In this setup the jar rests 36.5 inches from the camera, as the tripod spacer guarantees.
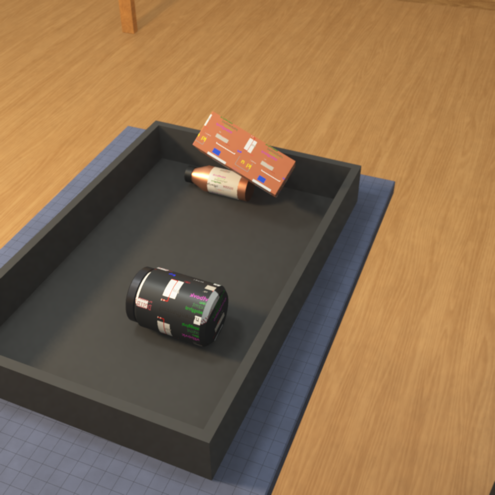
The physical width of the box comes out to 2.5 inches.
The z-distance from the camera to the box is 43.7 inches.
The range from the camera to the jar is 36.5 inches.
